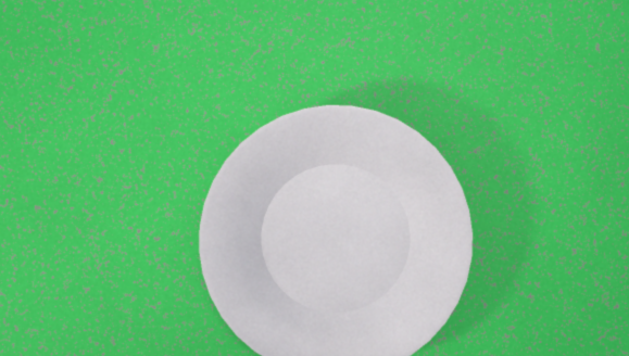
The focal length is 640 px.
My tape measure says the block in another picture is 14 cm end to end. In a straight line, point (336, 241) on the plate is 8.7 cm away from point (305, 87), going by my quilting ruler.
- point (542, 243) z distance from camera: 35.5 cm
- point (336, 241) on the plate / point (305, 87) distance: 8.7 cm
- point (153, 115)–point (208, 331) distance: 12.4 cm
